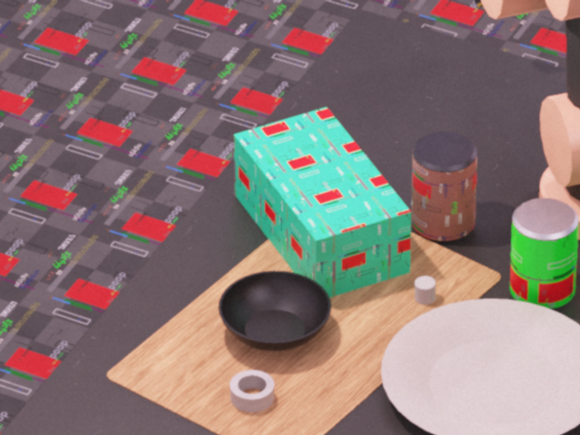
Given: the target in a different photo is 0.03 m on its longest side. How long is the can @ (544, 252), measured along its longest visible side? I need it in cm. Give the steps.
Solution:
Depth ≈ 488.0 cm
Edge pixels: (541, 305), (546, 198)
Apparent size = √((546 − 541)² + (305 − 198)²) = 107 px
Focal length ≈ 4340 px
Actual size = depth × apparent size / focal length = 488.0 × 107 / 4340 = 12.0 cm
